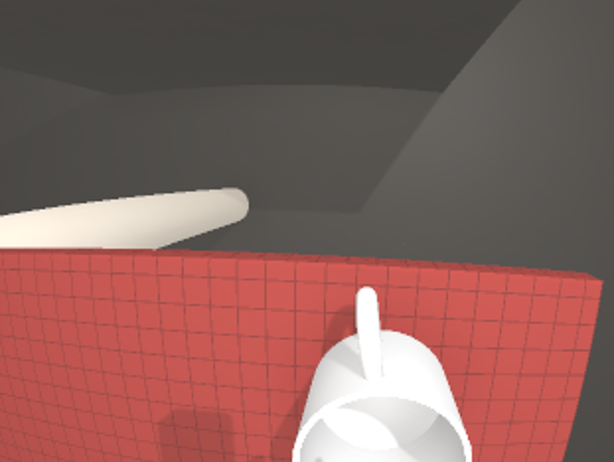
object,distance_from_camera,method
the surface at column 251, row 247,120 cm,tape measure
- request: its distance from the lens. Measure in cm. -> 120
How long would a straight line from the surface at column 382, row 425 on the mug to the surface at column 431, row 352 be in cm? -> 6
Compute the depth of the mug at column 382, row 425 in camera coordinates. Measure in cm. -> 26.4
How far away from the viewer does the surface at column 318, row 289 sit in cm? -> 26.4
